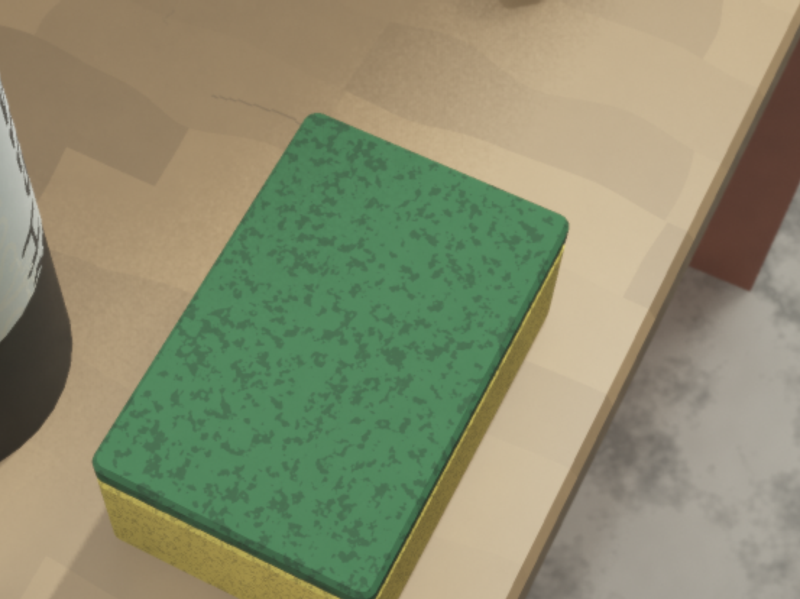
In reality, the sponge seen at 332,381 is 6 centimetres wide.
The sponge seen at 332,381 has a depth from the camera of 31 centimetres.
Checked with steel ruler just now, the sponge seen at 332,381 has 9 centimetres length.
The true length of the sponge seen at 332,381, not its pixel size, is 9 centimetres.
